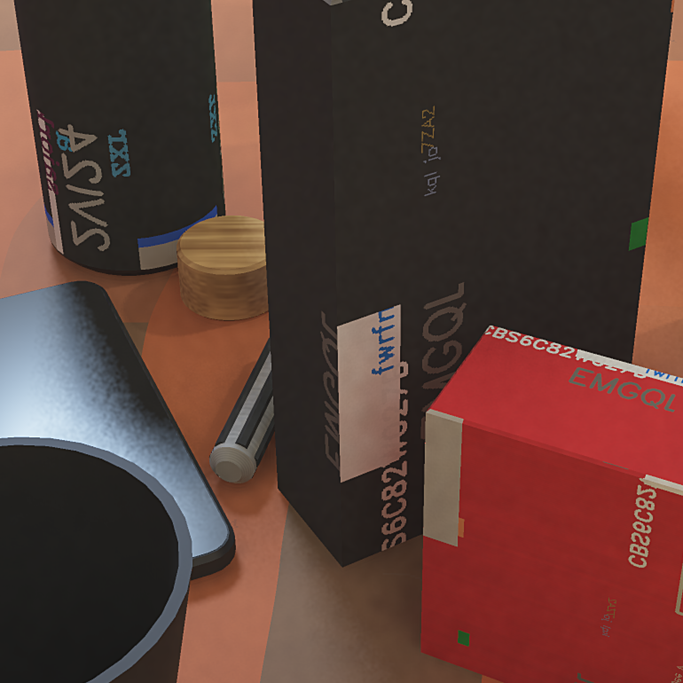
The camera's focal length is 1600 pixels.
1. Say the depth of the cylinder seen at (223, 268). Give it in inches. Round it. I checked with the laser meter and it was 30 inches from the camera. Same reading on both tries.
30 inches
